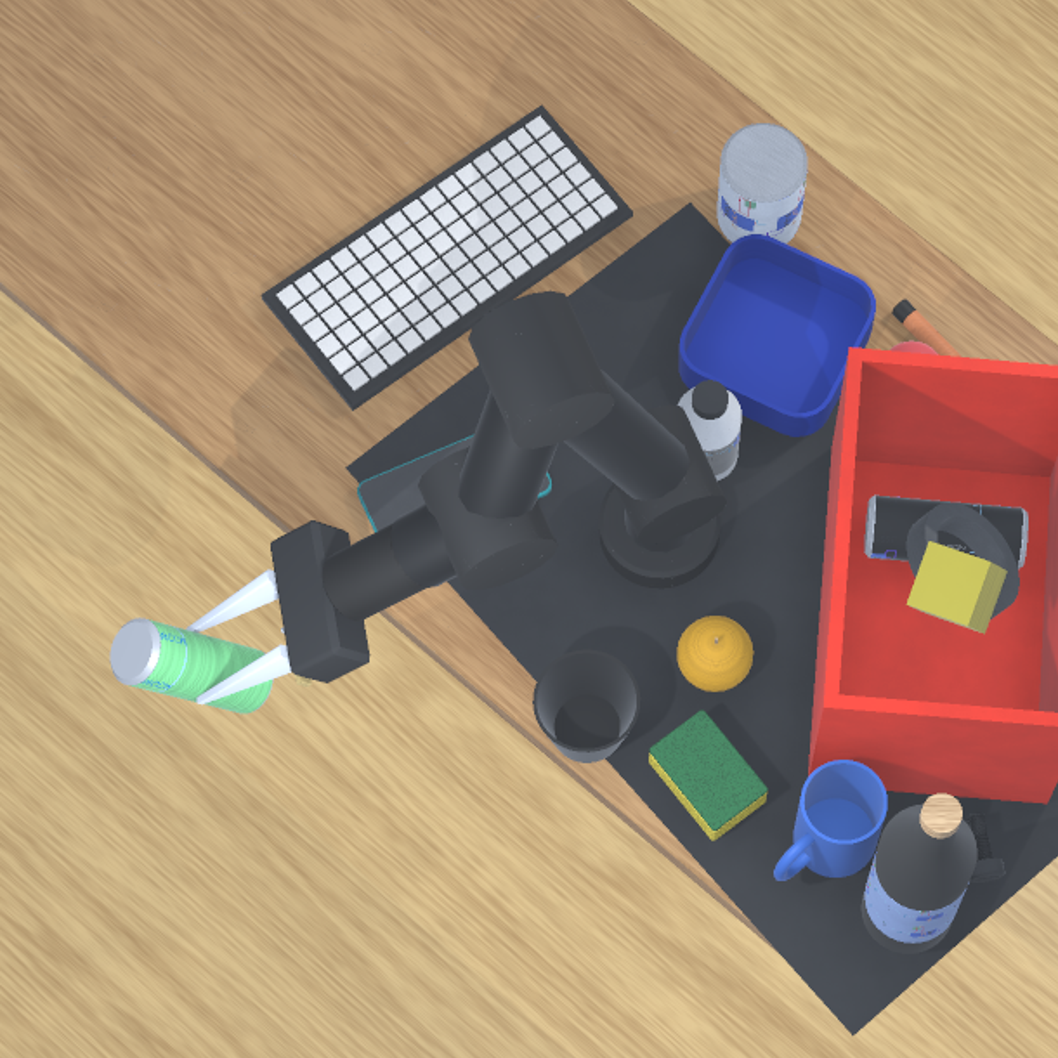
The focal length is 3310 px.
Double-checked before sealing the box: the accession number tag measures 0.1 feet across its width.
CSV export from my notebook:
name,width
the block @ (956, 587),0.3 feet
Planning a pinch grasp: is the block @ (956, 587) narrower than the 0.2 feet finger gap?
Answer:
No.
